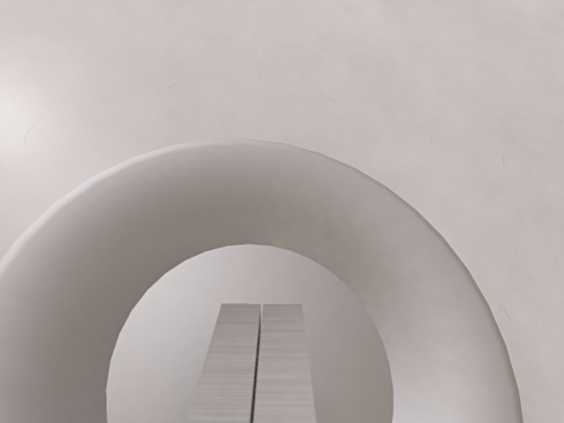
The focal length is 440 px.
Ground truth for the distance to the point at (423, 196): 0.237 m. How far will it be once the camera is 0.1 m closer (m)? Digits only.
0.137
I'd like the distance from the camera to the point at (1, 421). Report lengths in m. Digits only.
0.128
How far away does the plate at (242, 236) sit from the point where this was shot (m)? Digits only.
0.191
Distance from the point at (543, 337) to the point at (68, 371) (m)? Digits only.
0.208
